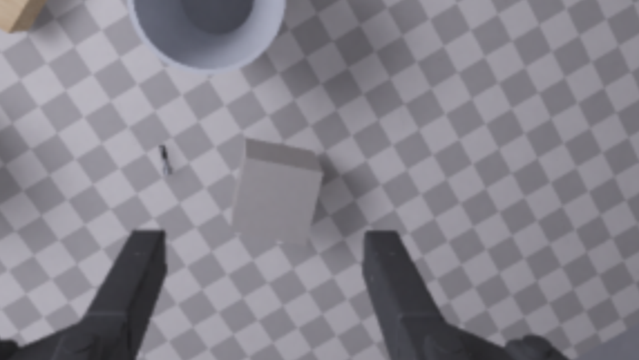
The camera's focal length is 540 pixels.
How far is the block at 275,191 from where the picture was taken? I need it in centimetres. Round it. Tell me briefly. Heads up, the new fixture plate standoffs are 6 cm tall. Around 36 cm.
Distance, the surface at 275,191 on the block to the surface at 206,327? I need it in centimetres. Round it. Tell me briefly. Around 15 cm, point to point.
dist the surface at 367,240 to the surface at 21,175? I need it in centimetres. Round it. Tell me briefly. Approximately 34 cm.
